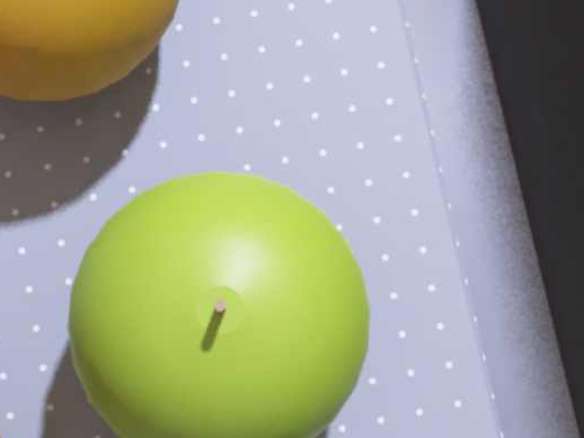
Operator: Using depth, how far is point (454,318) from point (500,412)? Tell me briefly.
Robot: Close to 0.862 meters.
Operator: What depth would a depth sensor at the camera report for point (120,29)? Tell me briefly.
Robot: Maybe 0.285 meters.
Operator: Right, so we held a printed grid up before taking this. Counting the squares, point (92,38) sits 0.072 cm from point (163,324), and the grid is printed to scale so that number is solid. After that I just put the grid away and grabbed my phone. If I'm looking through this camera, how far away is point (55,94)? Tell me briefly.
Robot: Roughly 0.296 meters from the viewpoint.
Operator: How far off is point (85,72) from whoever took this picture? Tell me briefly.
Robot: About 0.289 meters from the camera.
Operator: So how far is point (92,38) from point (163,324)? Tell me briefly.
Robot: It looks closer to 0.072 meters, so I'd double-check that 0.072 cm.
